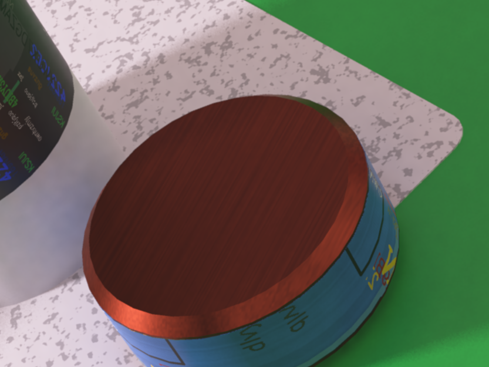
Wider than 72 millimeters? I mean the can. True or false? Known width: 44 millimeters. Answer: false
